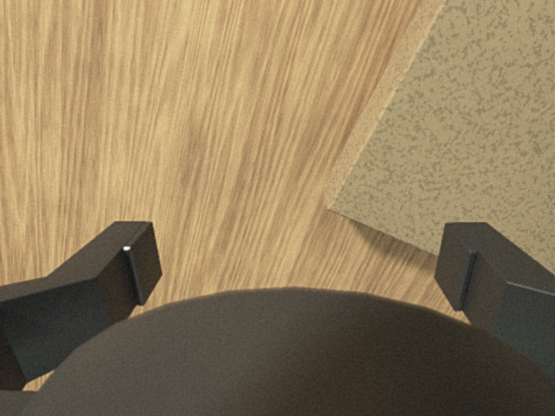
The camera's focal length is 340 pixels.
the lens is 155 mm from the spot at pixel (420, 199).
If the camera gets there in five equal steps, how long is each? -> That would be 31 mm.
